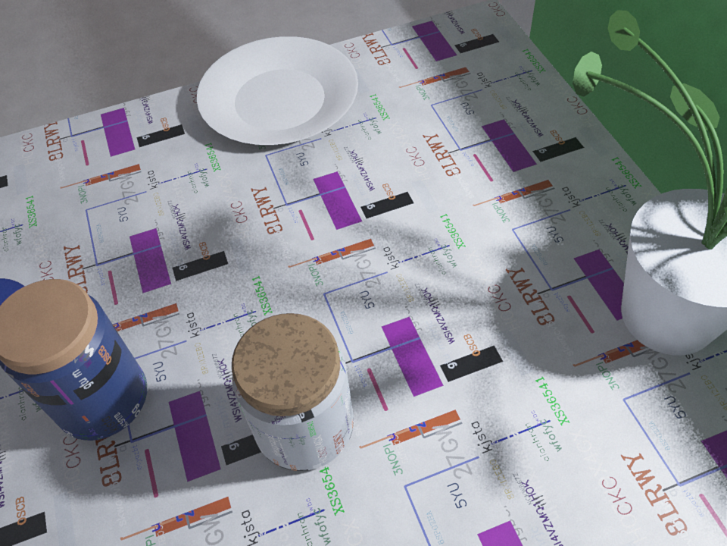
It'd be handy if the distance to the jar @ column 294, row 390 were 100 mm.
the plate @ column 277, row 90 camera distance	815 mm
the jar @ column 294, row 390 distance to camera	474 mm
